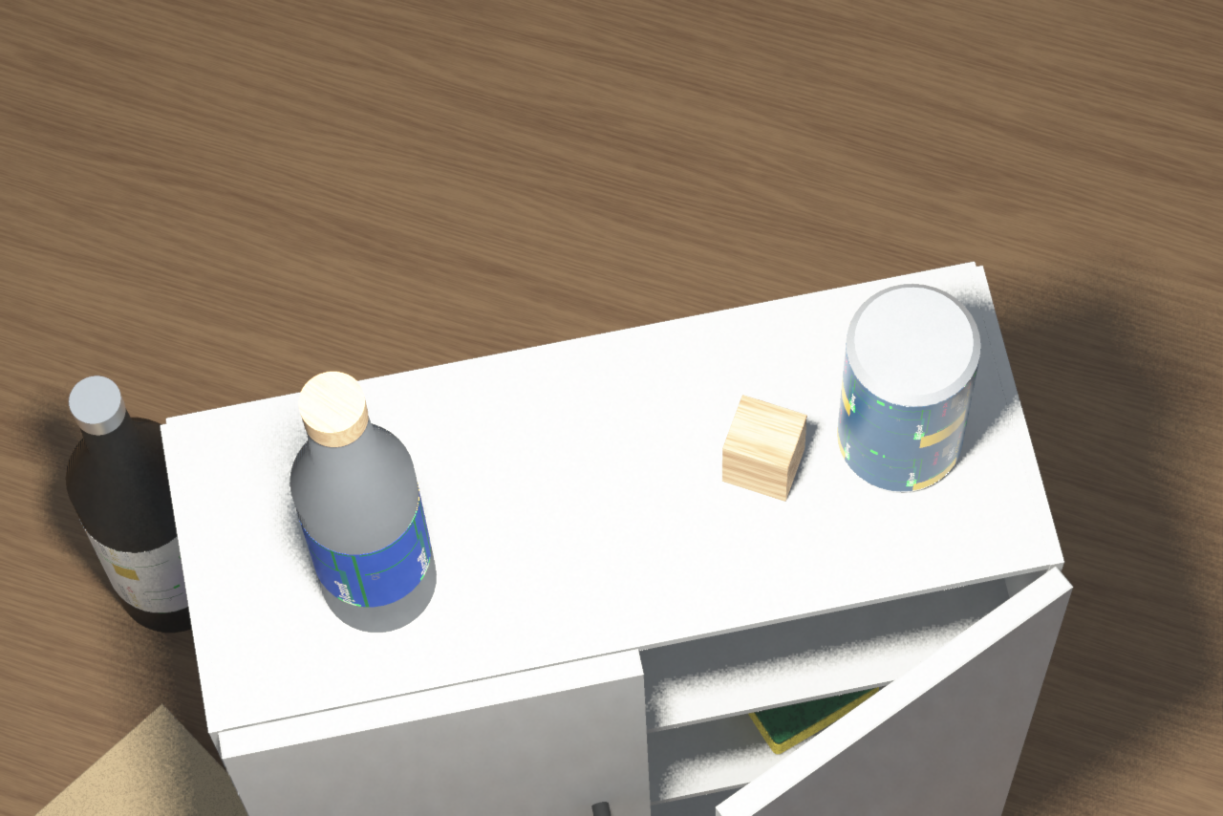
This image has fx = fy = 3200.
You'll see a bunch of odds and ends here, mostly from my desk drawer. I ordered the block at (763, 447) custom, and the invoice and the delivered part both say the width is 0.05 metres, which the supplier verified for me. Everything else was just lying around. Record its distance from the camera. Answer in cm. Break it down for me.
True size = 5.0 cm (as stated)
Endpoints: (727, 436), (799, 459)
Size in the image = sqrt((799 - 727)^2 + (459 - 436)^2) = 76 px
Distance from the camera = focal length * true size / size in the image = 3200 * 5.0 / 76 = 210.5 cm
